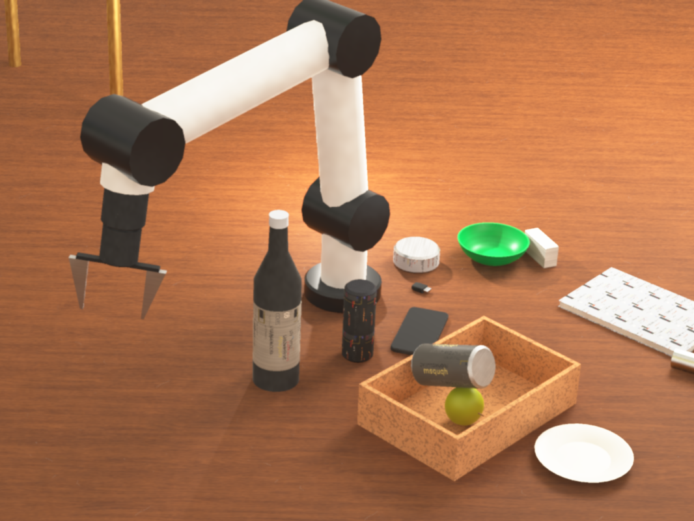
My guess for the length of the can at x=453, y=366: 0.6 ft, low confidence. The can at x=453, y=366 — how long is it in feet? My estimate is 0.4 ft.
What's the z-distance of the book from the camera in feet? Looks like 9.1 ft.
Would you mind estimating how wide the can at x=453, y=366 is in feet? Something like 0.2 ft.
